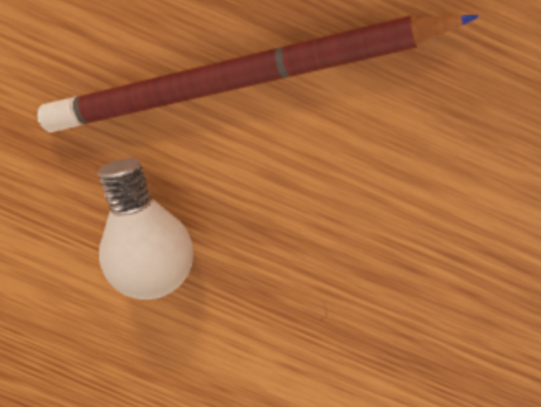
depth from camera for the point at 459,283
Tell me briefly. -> In camera coordinates, the point at 459,283 has a depth of 19.5 cm.
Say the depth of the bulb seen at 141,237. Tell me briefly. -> The bulb seen at 141,237 sits 18.6 cm from the camera.
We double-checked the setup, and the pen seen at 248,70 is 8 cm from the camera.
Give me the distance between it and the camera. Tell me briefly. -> The range from the camera to the pen seen at 248,70 is 8 cm.
